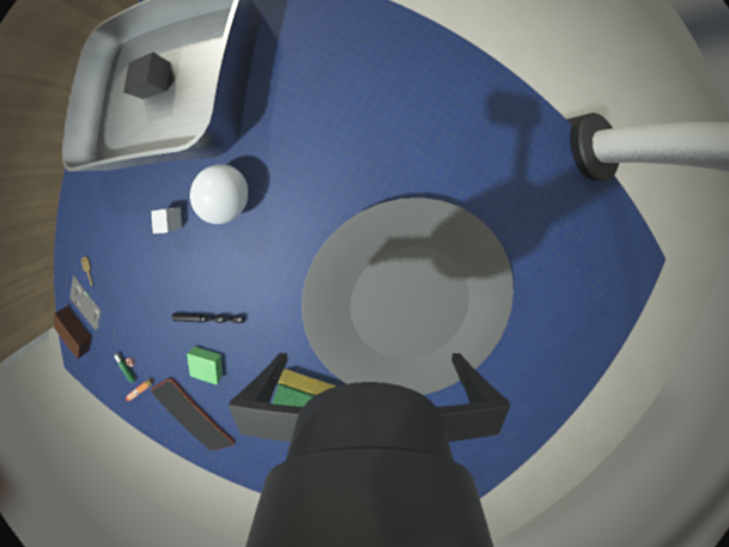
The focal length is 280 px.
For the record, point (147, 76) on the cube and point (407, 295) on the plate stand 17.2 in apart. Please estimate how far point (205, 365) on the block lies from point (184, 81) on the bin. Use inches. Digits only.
15.5
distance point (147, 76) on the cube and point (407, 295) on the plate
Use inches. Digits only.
17.2
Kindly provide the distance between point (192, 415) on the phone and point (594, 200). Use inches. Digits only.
30.2
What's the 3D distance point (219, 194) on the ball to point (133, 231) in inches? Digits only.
8.2
